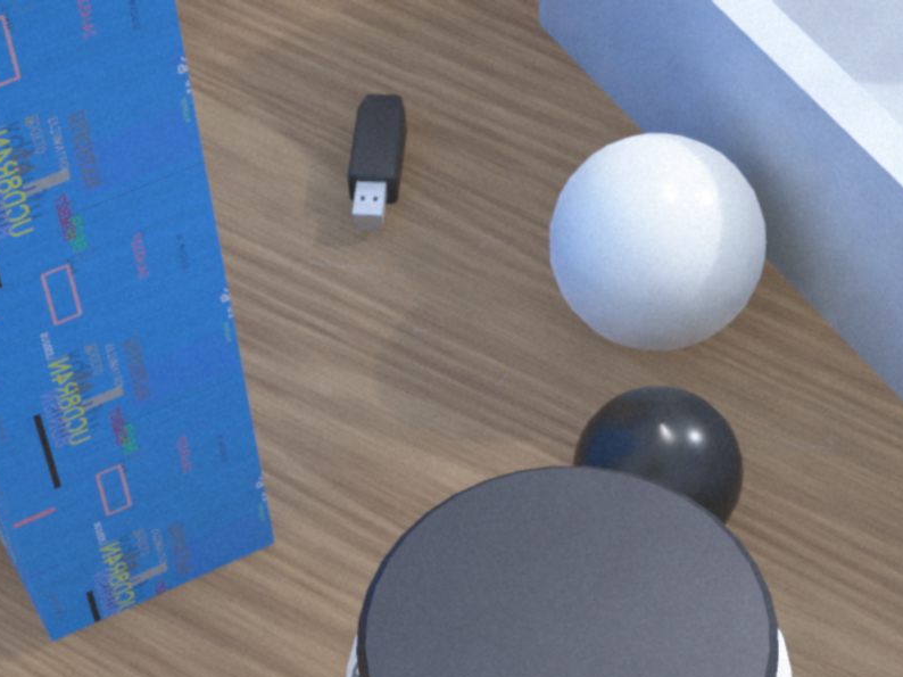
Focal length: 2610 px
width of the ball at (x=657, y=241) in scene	5 centimeters
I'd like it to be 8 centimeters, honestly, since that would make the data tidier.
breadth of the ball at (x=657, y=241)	5 centimeters
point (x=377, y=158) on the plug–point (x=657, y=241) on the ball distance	11 centimeters
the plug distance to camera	73 centimeters
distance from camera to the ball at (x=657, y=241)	66 centimeters
